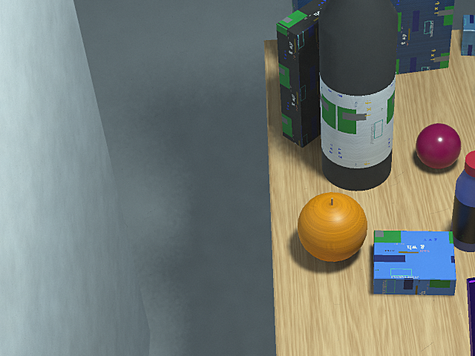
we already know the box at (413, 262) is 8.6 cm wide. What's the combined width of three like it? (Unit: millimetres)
258 mm

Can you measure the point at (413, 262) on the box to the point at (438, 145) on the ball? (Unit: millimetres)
166 mm

